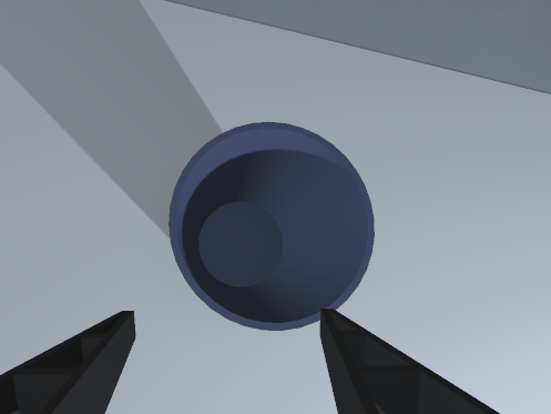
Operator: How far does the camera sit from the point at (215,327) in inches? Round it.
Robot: 11in
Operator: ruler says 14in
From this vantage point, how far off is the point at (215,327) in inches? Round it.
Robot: 14in
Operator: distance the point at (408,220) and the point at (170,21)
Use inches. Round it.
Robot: 12in
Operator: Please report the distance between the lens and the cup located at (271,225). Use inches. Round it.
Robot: 15in
